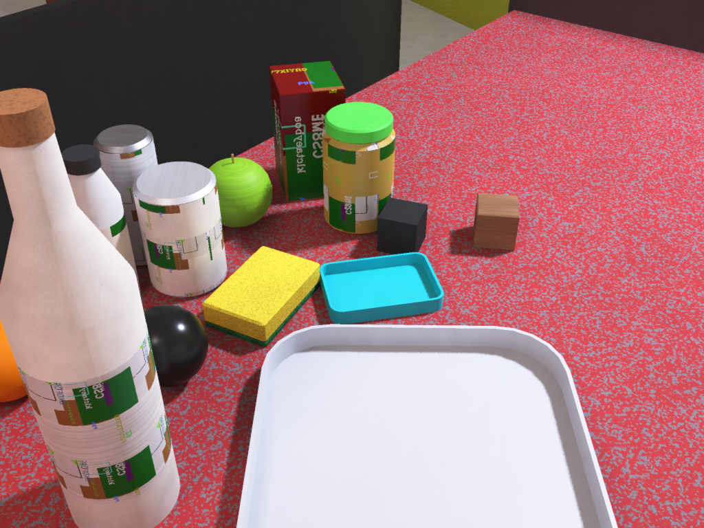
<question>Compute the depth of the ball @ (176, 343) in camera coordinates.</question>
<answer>587 millimeters, roughly.</answer>
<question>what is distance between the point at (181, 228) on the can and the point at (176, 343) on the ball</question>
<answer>Somewhere around 124 millimeters.</answer>
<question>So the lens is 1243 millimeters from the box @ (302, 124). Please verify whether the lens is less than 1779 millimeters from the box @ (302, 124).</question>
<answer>yes</answer>
